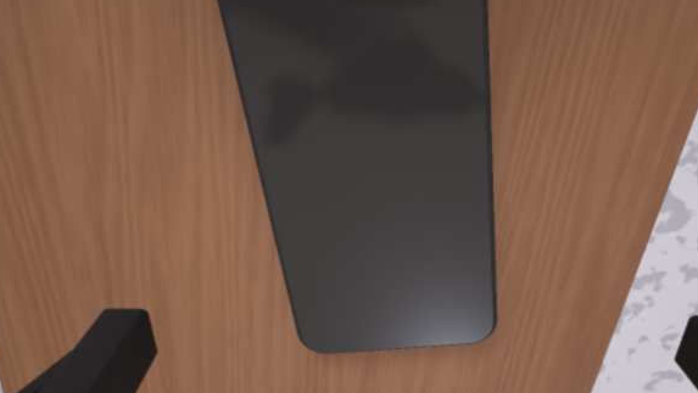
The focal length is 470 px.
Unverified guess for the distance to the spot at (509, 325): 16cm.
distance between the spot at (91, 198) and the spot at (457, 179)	13.2cm.
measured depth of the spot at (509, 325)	18.6cm.
